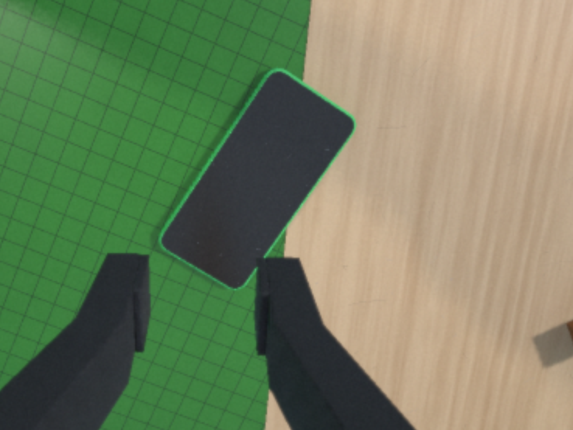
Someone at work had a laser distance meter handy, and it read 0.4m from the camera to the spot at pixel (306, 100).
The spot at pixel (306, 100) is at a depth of 0.4m.
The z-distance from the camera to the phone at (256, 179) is 0.41m.
